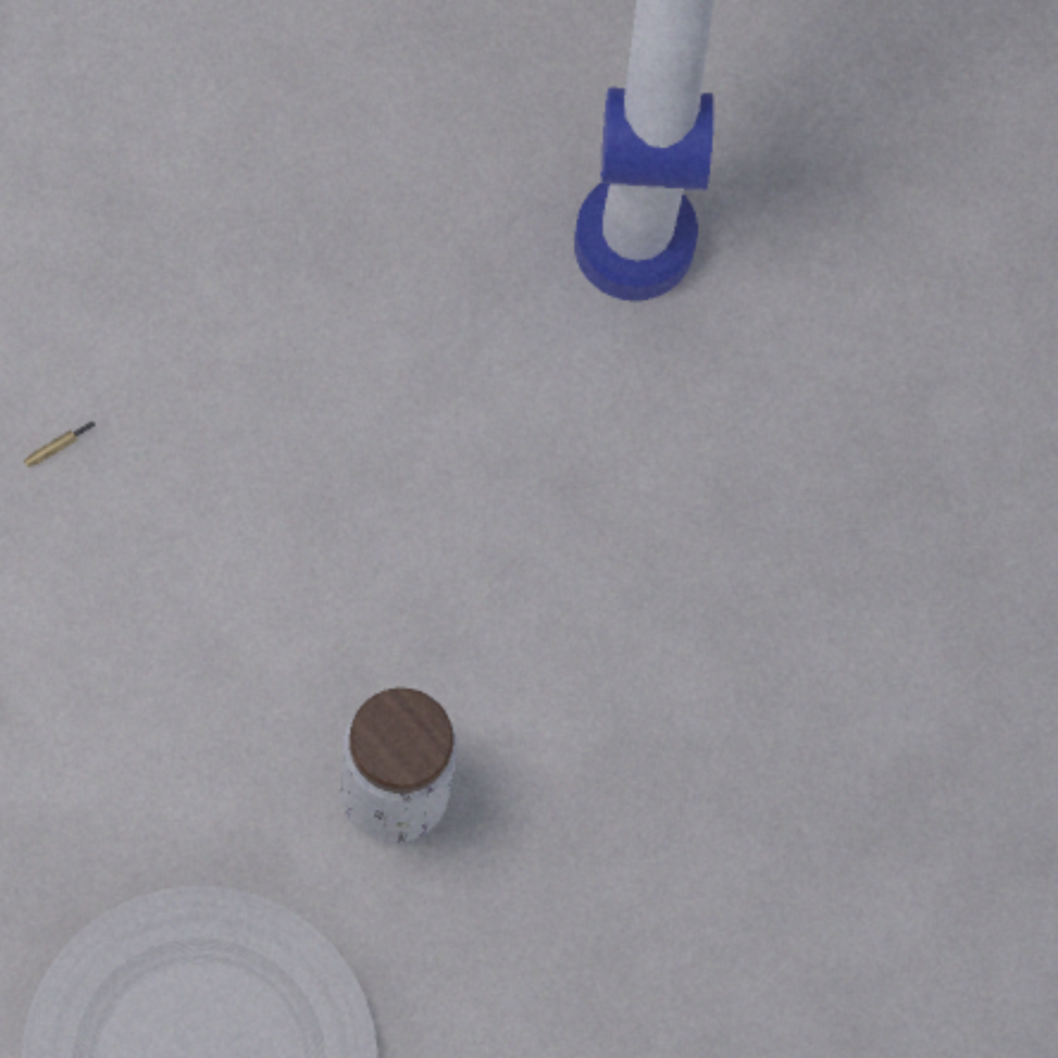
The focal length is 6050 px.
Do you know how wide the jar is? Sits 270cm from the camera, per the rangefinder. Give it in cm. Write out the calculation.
Depth = 270.0 cm (from the question)
Edges: (344, 756), (452, 774)
Size in the image = sqrt((452 - 344)^2 + (774 - 756)^2) = 109 px
Actual size = depth * size in the image / focal length = 270.0 * 109 / 6050 = 4.9 cm
